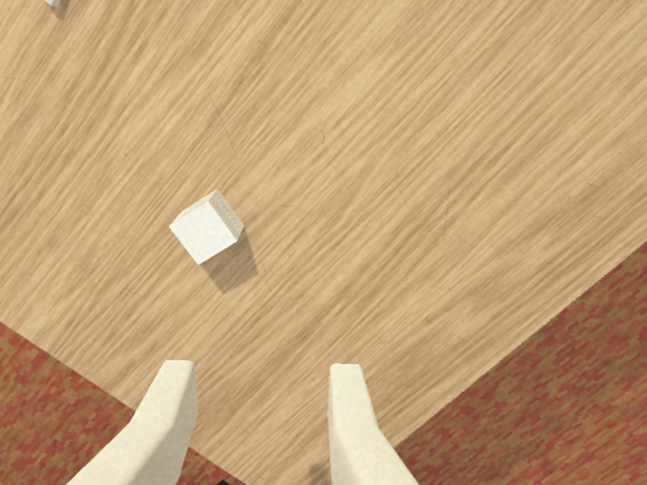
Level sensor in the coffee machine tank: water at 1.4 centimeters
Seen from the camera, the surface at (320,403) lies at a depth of 29.8 centimeters.
